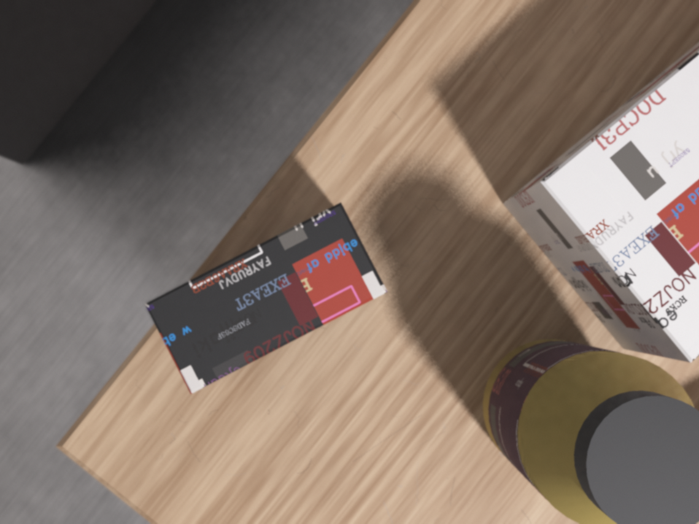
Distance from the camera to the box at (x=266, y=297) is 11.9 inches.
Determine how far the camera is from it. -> 11.9 inches.
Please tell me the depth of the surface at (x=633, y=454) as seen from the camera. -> ~9.3 inches.
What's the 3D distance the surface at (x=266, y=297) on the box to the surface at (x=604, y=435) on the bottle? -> ~4.2 inches.
